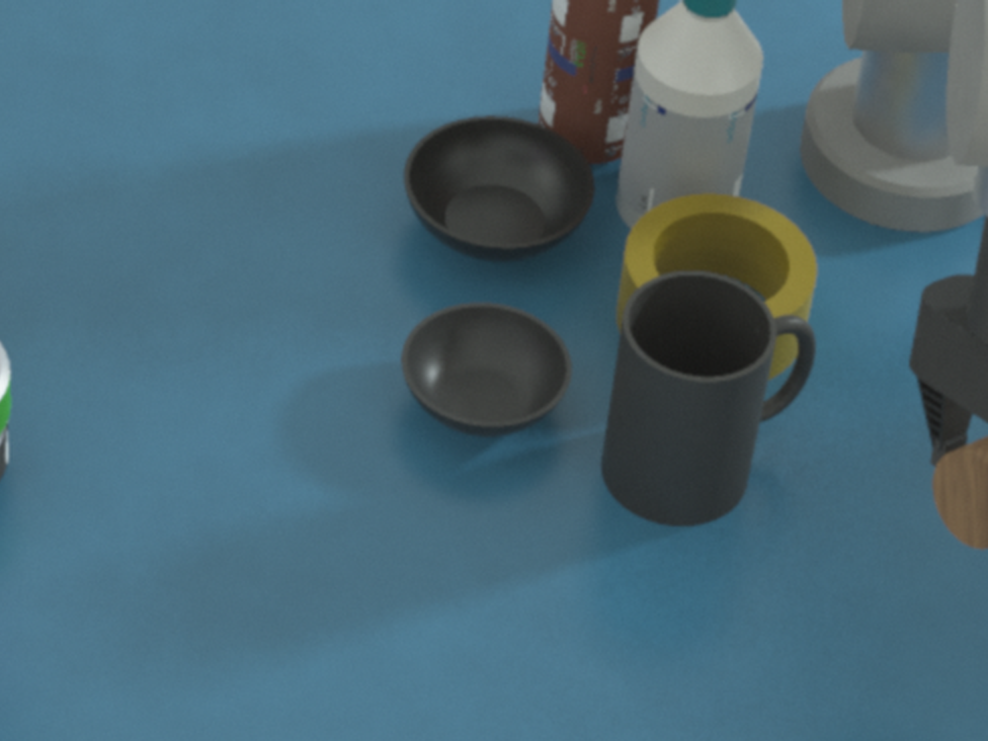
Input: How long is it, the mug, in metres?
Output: 0.13
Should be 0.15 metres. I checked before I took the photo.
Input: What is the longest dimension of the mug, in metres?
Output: 0.15
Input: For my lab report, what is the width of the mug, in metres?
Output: 0.1
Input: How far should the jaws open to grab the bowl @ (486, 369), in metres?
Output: 0.1
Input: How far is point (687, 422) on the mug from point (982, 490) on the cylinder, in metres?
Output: 0.19
